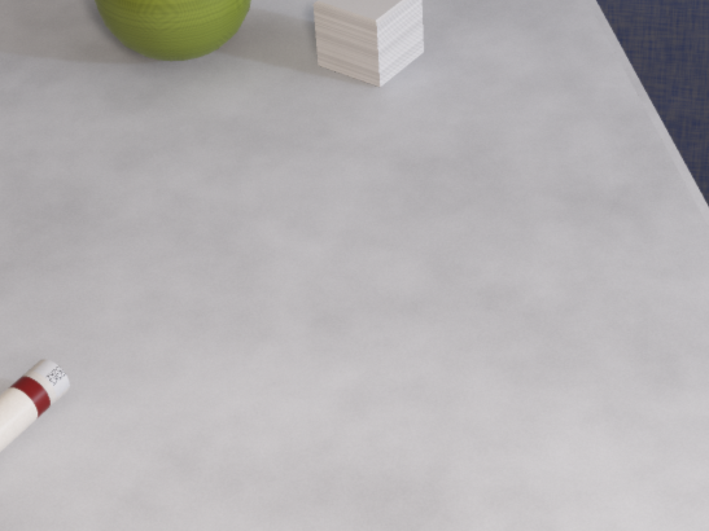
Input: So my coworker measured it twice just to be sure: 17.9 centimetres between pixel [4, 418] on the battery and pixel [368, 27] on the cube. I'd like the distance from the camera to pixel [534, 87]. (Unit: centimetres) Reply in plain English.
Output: 57.9 centimetres from the camera.
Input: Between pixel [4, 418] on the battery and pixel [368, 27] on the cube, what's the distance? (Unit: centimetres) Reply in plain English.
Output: Based on your figure, 17.9 centimetres.
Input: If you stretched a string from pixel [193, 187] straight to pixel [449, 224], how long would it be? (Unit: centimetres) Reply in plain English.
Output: 7.6 centimetres
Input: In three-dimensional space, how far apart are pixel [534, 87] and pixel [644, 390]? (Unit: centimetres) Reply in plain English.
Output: It comes to 14.1 centimetres.
